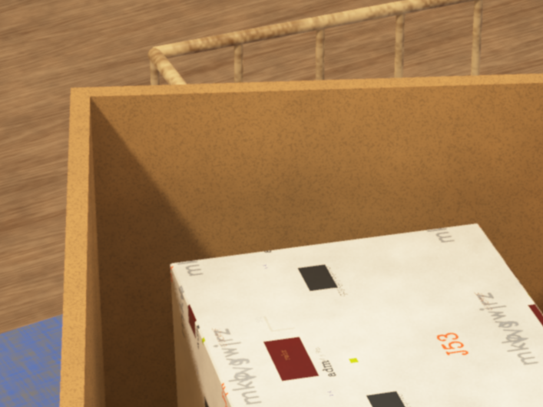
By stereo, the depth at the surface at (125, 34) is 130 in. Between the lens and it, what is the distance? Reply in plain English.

The camera is 130 in from the surface at (125, 34).

